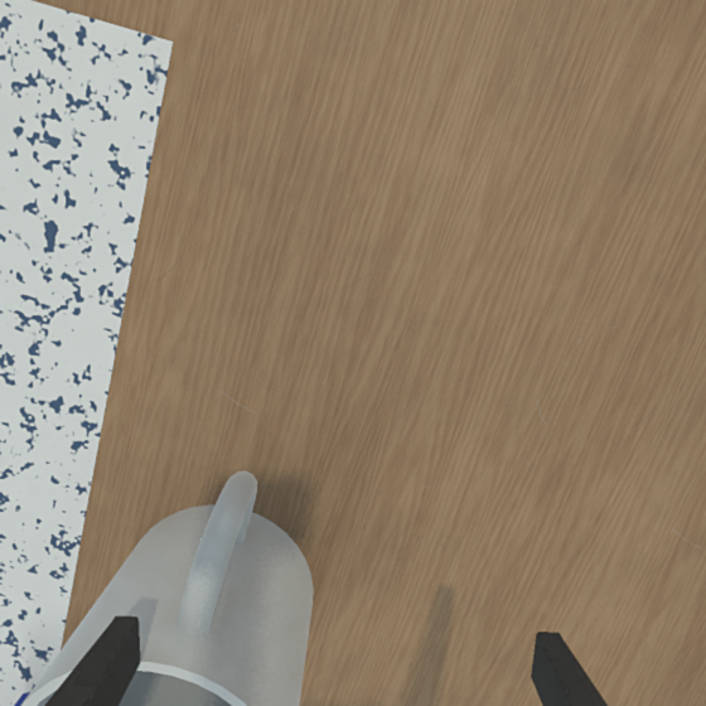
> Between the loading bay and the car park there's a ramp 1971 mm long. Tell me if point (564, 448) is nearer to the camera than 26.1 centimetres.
yes
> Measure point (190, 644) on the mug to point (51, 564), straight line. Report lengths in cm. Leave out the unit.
11.9
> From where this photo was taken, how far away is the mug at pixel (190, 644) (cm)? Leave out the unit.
15.5
